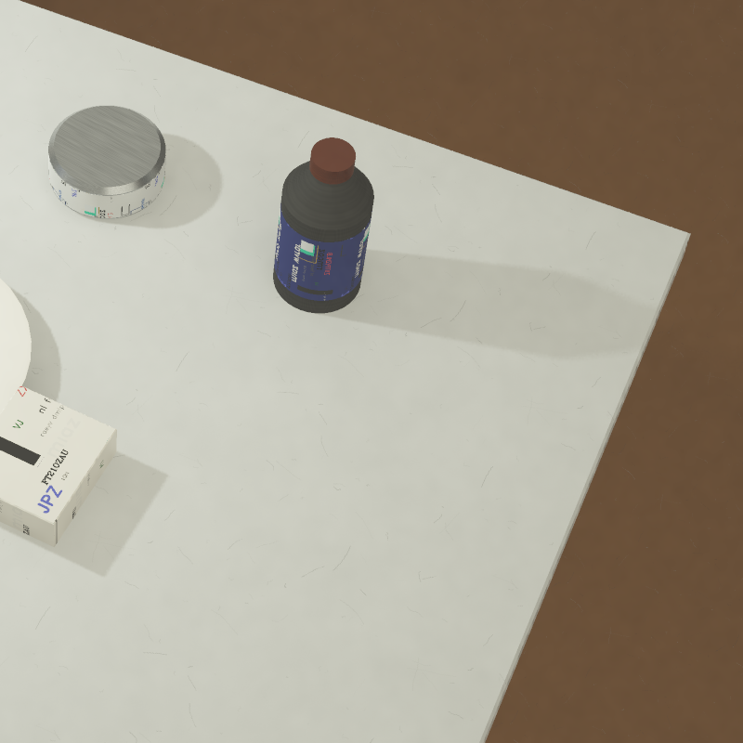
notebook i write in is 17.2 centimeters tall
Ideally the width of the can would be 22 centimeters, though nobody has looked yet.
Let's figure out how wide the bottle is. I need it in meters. 0.06 m.
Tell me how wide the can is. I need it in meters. 0.08 m.
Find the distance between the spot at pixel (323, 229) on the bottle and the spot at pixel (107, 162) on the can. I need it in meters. 0.19 m.
